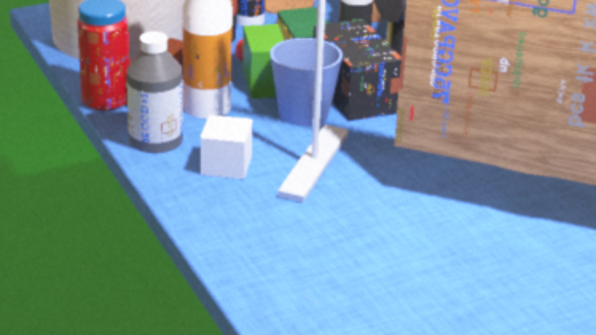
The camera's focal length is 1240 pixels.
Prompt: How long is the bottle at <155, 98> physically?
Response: ~14 centimetres.

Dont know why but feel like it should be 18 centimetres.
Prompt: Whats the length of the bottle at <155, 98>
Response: ~14 centimetres.

